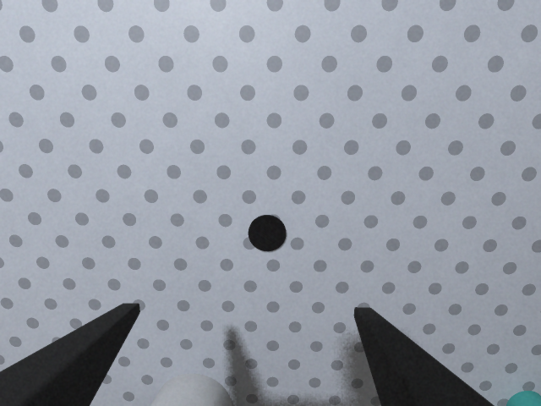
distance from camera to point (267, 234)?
20.7 cm.
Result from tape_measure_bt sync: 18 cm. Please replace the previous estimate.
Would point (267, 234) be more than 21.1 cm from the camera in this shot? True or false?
False.
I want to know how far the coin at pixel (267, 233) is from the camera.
18 cm.
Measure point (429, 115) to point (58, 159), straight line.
20.4 cm.
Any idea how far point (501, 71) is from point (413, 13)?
5.4 cm.
